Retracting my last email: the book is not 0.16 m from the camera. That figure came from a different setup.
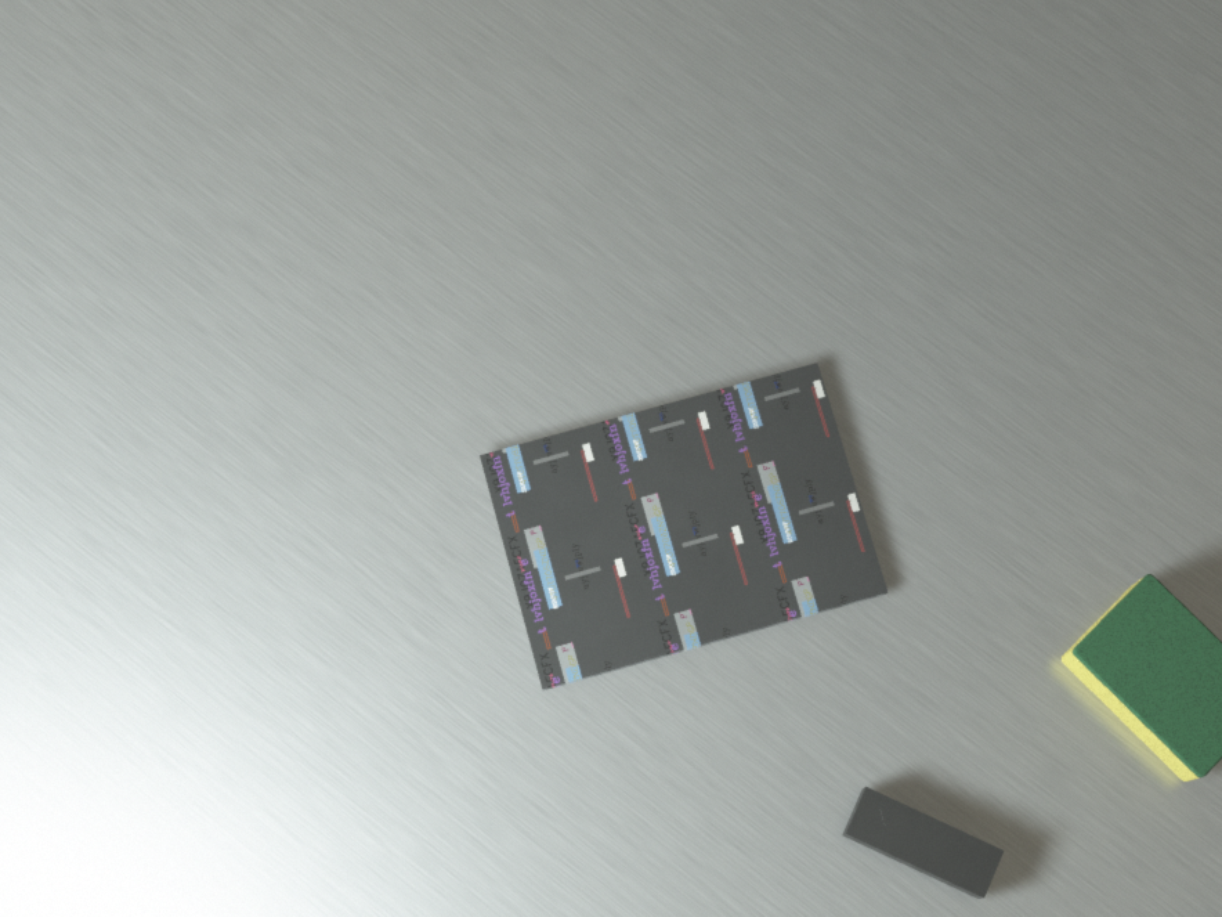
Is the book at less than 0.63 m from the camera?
nope
